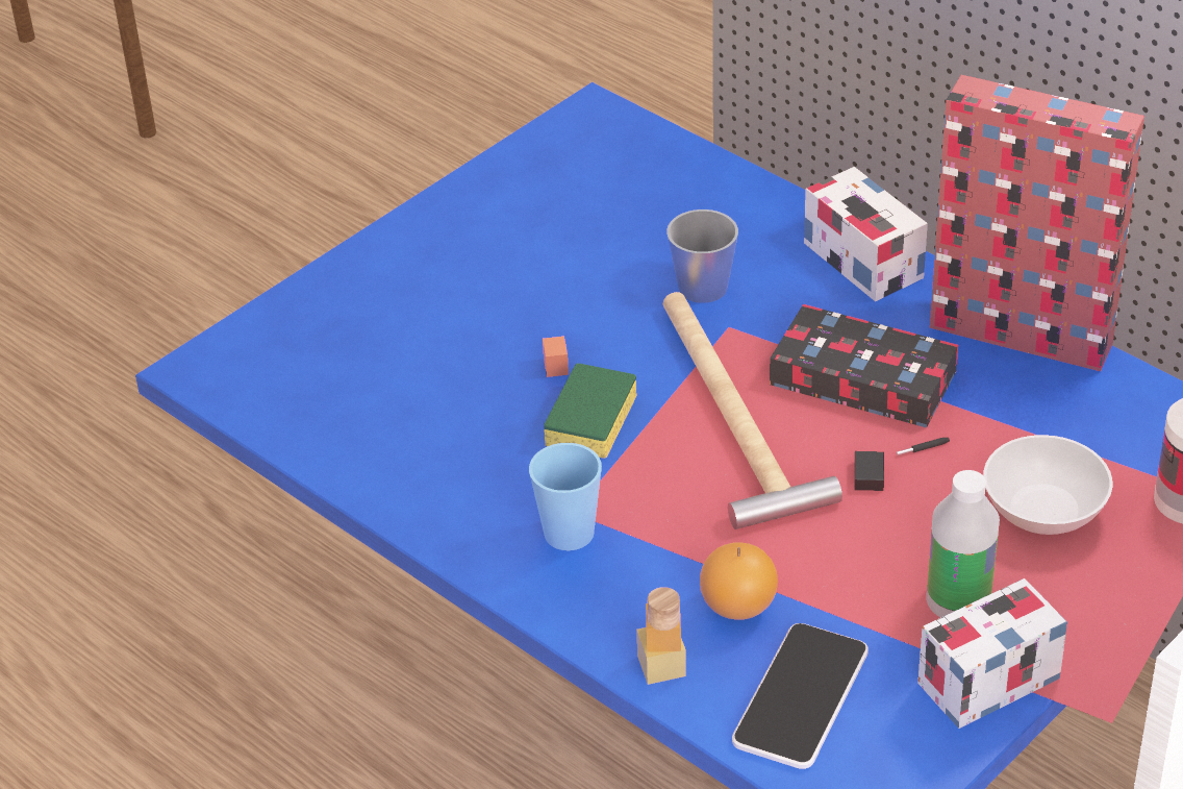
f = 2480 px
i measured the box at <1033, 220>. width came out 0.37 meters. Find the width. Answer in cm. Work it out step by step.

Physical size: about 37.0 cm (given)
There's nothing to calculate: the width is 37.0 cm.
